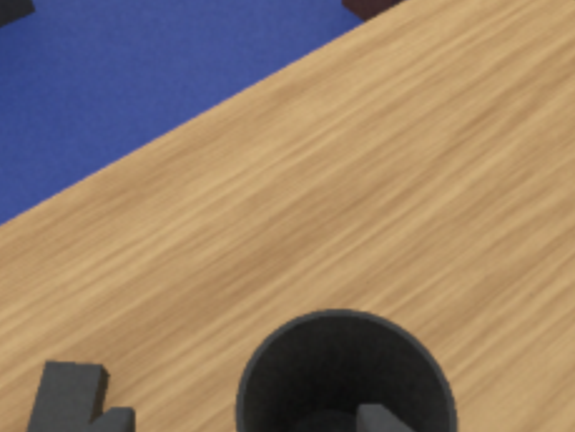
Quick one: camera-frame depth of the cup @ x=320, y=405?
12.7 in

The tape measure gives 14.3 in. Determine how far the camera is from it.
14.3 in

